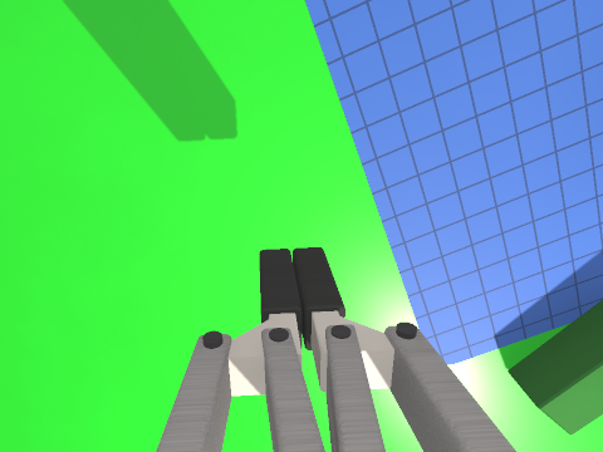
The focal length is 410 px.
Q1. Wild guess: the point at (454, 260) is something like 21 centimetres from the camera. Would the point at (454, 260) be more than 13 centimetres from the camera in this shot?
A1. yes

